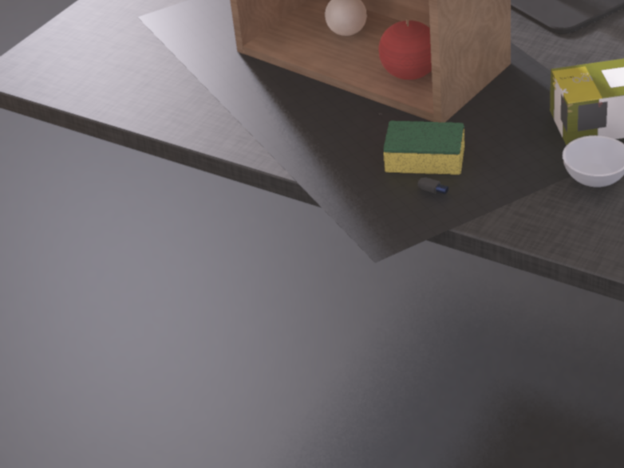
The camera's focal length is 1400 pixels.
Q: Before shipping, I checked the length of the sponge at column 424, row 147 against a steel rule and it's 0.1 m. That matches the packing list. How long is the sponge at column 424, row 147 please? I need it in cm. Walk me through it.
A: Actual span = 10.0 cm (from the question)
Answer: 10.0 cm
